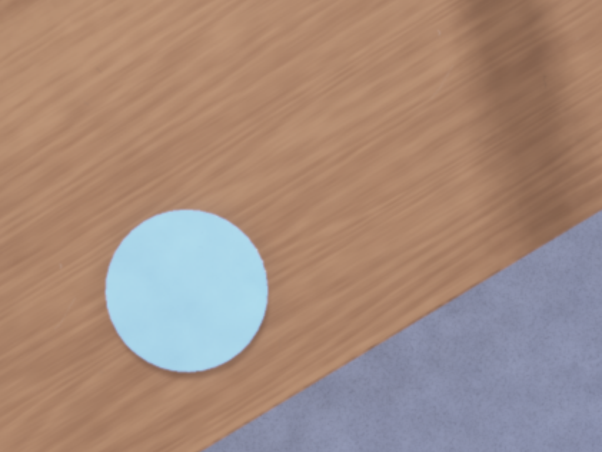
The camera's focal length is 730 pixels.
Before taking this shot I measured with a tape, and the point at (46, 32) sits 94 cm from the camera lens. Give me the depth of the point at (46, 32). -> 94 cm
